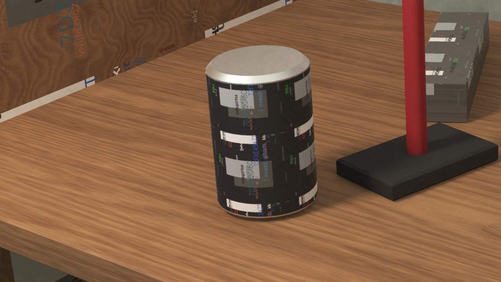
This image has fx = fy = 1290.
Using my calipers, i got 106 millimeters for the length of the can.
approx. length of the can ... 106 millimeters
